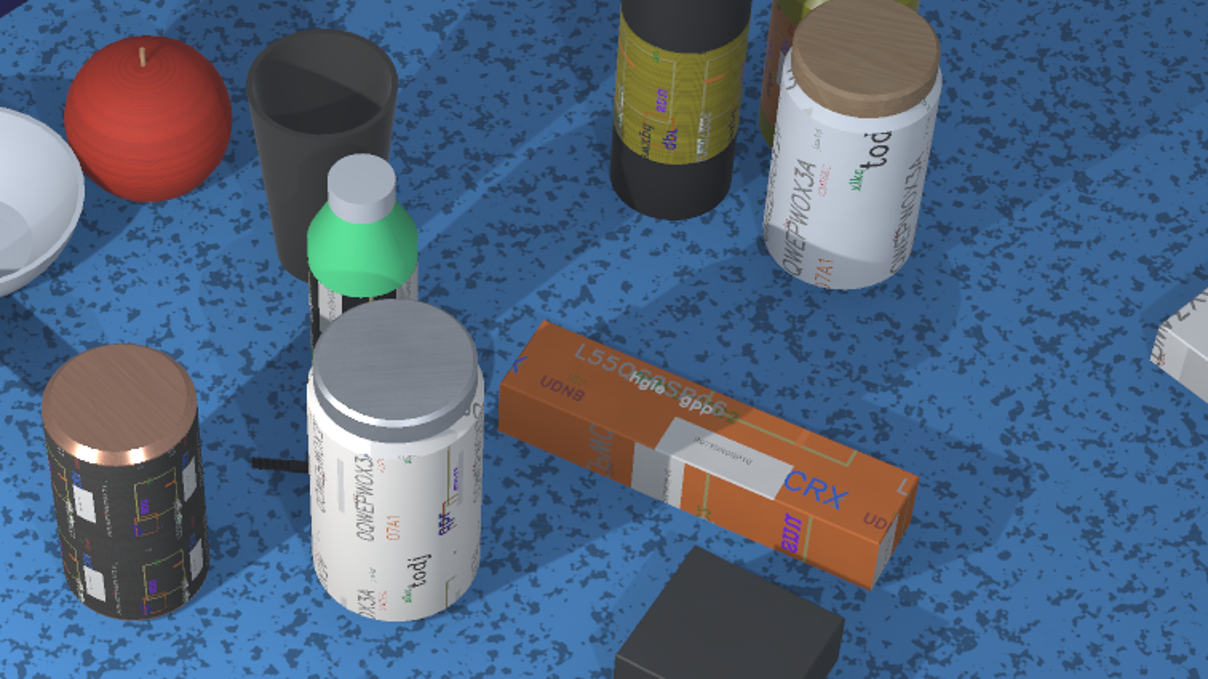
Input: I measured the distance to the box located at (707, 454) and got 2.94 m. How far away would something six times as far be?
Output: 17.64 m
